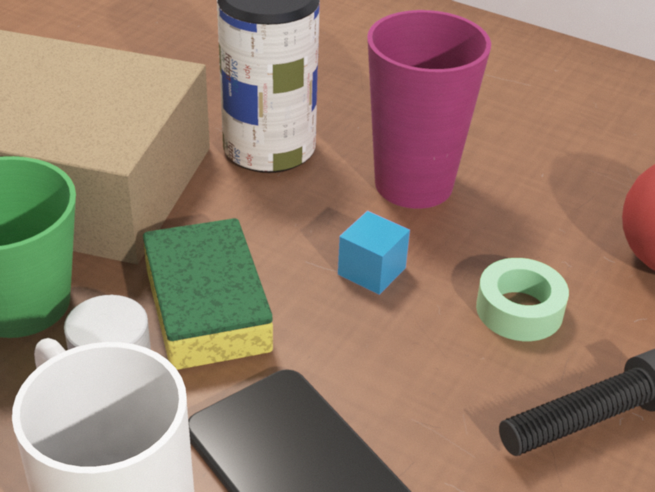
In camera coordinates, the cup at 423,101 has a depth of 635 mm.
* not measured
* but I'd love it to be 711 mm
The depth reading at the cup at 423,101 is 635 mm.
